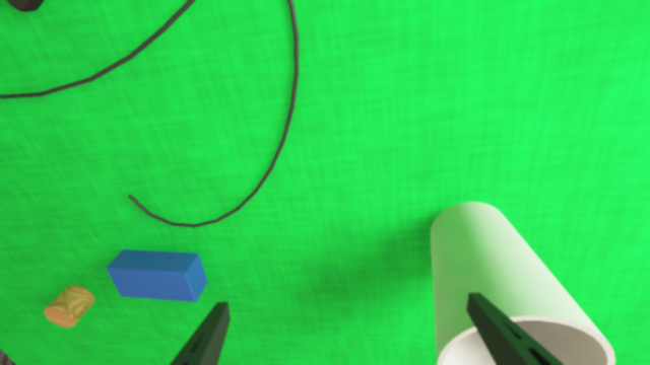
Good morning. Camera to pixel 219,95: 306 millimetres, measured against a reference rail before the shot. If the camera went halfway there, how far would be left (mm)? 153
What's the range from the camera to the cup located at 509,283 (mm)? 223
